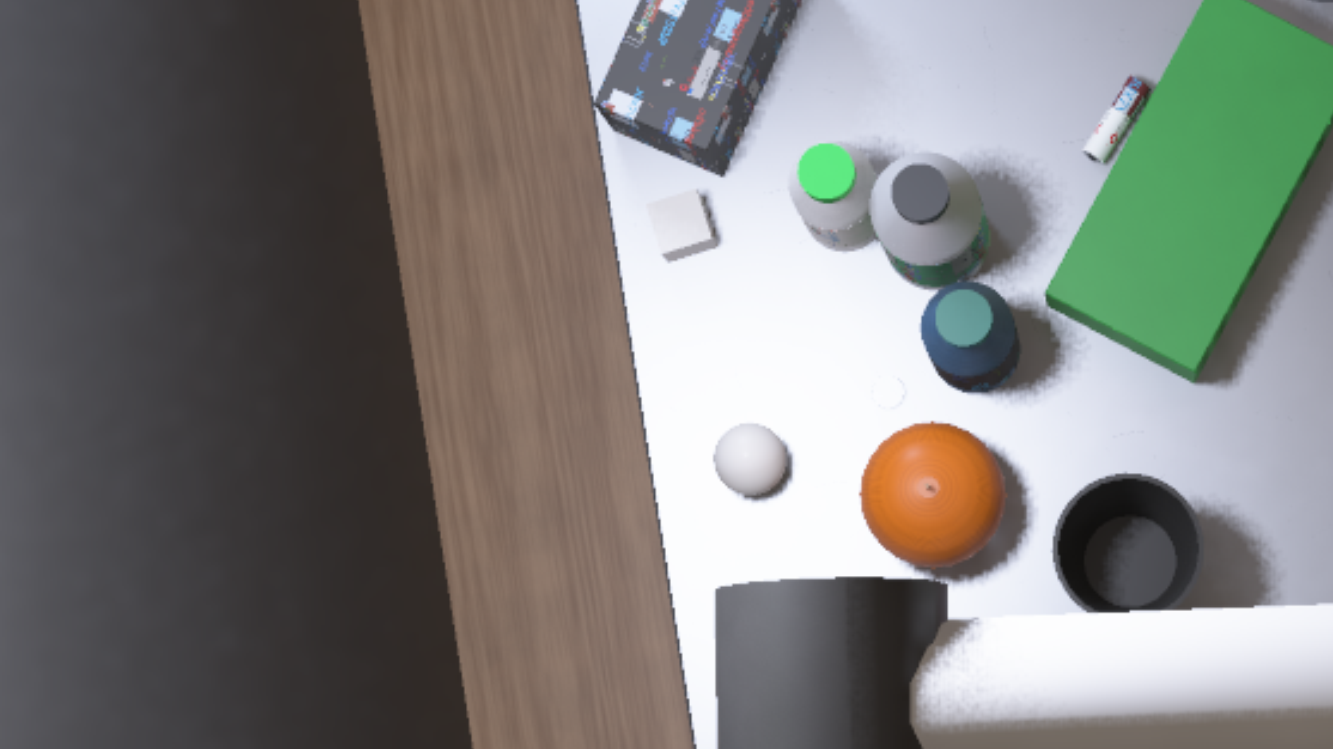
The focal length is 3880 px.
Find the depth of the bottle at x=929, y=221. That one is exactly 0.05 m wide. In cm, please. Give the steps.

Actual size = 5.0 cm (given)
Endpoints: (880, 237), (979, 203)
Size in pixels = √((979 − 880)² + (237 − 203)²) = 105 px
Distance = focal length × actual size / size in pixels = 3880 × 5.0 / 105 = 184.8 cm
